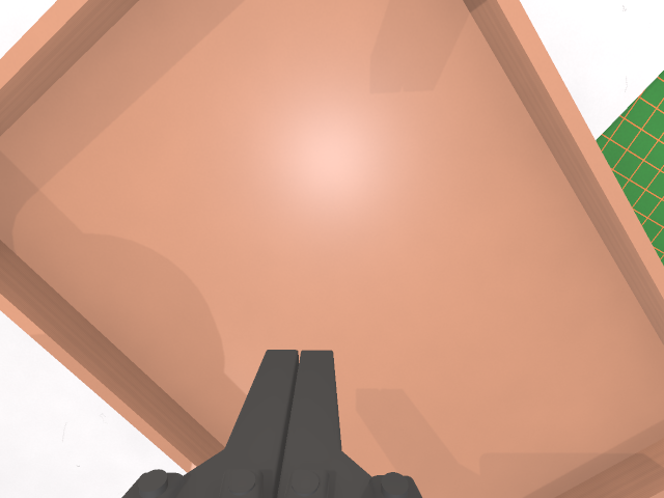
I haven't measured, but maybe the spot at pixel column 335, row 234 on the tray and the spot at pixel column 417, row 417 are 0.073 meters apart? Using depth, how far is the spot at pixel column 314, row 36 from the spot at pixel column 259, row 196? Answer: 0.057 meters.
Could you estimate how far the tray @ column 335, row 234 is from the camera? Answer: 0.149 meters.
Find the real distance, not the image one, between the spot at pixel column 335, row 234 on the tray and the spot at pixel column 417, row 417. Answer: 0.093 meters.
